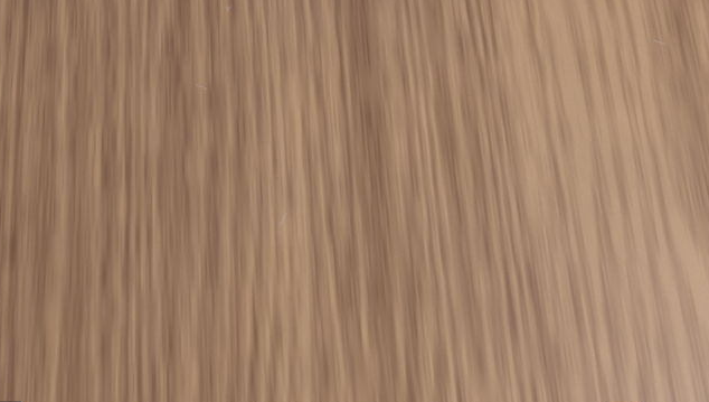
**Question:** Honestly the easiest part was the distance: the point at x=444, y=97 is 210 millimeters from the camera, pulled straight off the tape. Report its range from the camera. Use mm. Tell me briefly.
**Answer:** Relative to the camera, the point at x=444, y=97 sits at a depth of 210 millimeters.

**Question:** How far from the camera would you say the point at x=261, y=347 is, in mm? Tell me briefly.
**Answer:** The range from the camera to the point at x=261, y=347 is 196 millimeters.

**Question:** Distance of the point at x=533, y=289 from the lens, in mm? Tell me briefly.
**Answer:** Seen from the camera, the point at x=533, y=289 lies at a depth of 197 millimeters.

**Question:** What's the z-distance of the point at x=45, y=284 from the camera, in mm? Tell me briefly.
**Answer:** Seen from the camera, the point at x=45, y=284 lies at a depth of 201 millimeters.

